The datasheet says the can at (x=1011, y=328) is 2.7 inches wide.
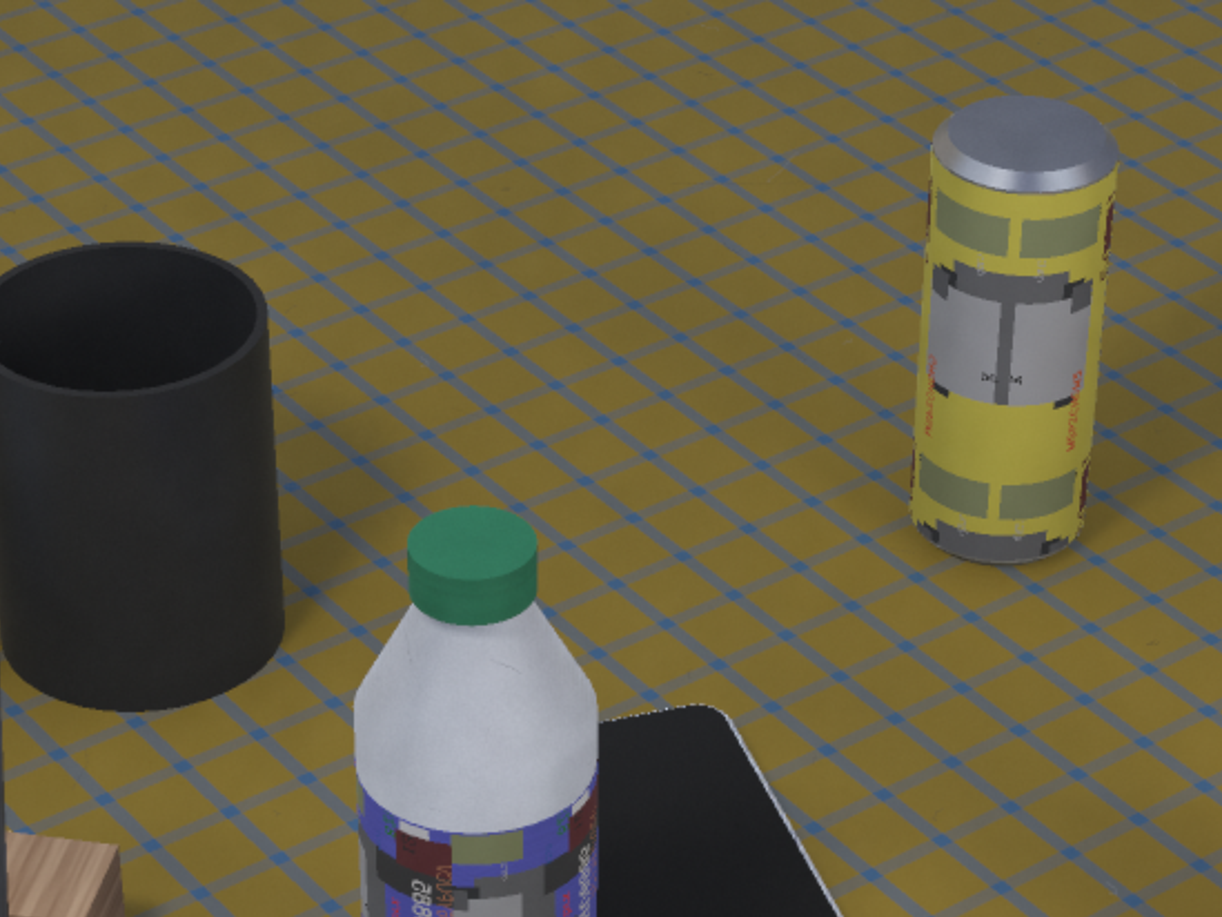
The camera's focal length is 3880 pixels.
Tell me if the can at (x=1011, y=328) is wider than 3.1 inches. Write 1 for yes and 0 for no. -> 0
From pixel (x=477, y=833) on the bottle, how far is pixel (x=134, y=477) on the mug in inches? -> 10.2 inches
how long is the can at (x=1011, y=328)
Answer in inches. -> 7.2 inches
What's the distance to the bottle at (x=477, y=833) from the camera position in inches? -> 47.2 inches
